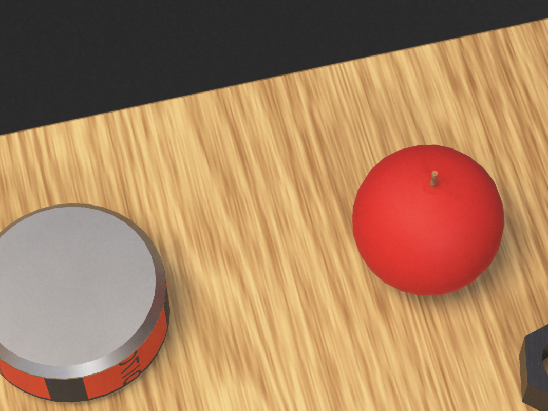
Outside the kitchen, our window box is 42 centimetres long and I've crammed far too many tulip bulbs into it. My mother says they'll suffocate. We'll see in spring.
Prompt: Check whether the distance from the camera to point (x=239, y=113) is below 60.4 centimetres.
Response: No.

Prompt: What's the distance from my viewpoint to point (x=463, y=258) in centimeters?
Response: 70.5

